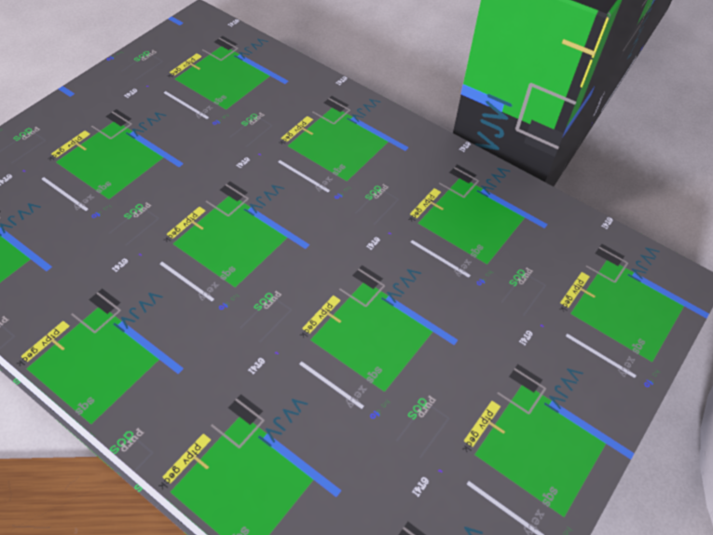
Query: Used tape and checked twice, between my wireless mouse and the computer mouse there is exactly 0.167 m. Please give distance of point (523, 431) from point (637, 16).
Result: Estimated: 0.154 m.
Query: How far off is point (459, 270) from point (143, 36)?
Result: I'd say 0.155 m.
